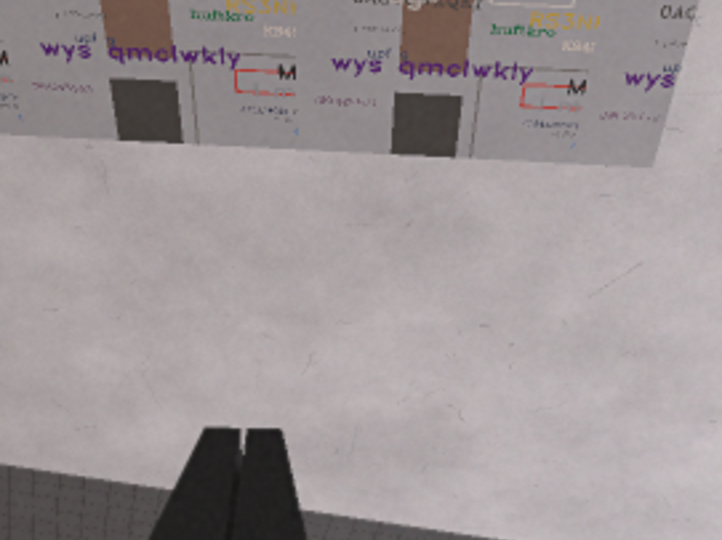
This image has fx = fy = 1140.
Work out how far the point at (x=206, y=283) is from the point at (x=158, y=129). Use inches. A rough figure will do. 3
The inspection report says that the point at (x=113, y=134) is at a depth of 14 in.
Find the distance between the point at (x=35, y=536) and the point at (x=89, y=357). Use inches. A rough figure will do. 60
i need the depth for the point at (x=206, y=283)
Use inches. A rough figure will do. 16
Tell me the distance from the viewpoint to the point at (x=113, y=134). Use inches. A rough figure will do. 14
